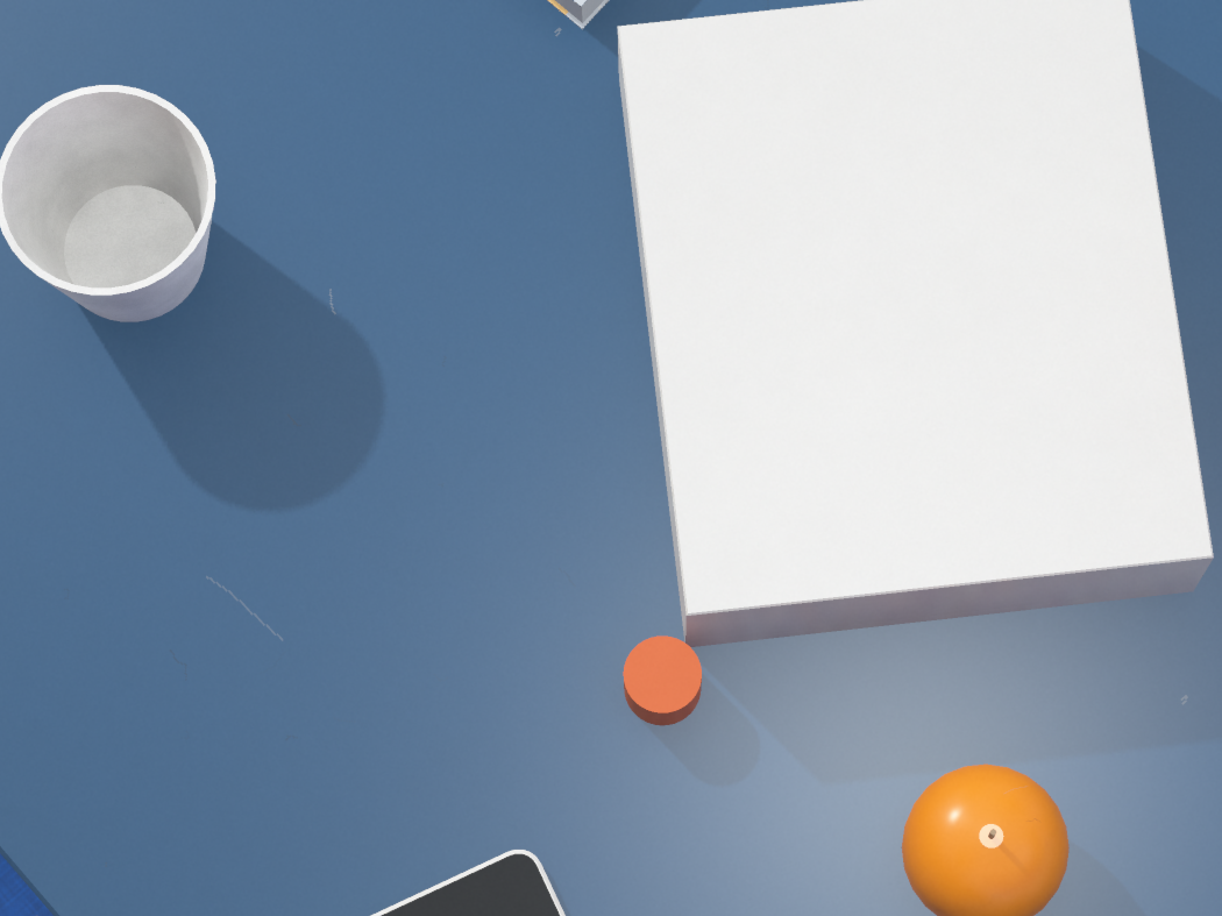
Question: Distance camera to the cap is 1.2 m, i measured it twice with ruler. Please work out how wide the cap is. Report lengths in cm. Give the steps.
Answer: Distance from the camera = 120.0 cm (your figure)
Edge pixels: (624, 680), (701, 680)
Apparent size = 701 - 624 = 77 px
Focal length ≈ 3990 px
Actual size = distance from the camera × apparent size / focal length = 120.0 × 77 / 3990 = 2.3 cm
